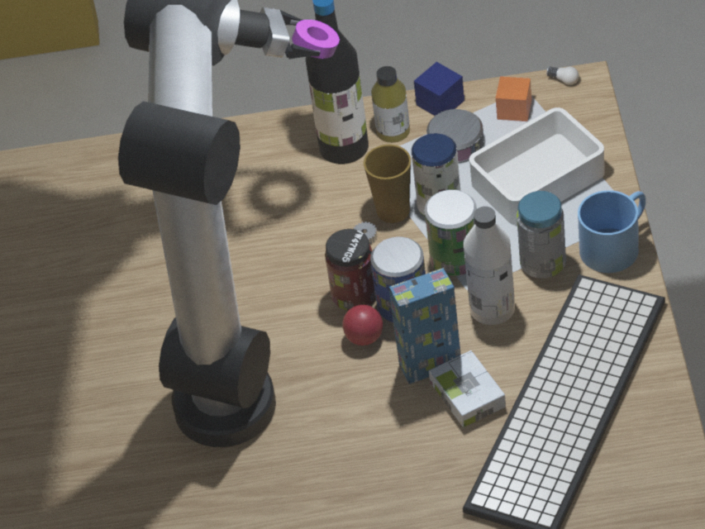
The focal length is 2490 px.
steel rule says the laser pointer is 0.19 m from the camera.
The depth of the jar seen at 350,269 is 3.48 m.
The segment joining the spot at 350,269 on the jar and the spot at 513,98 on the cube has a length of 0.44 m.
